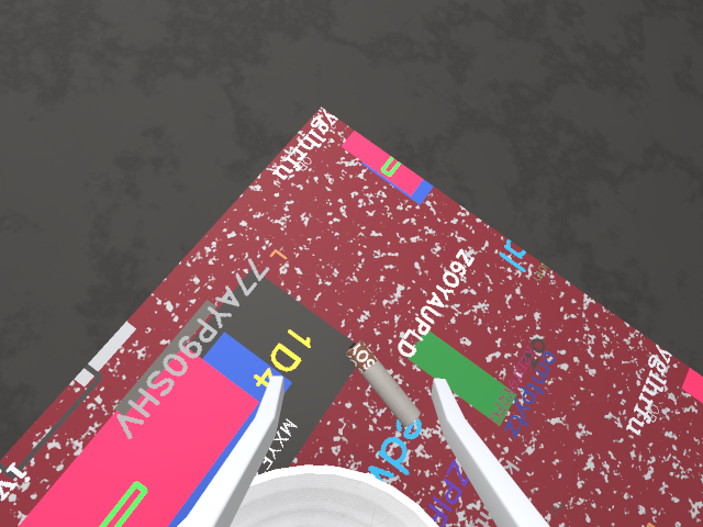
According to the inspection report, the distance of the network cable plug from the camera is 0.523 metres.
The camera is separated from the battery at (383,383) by 0.182 metres.
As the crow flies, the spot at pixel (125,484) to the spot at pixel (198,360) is 0.057 metres.
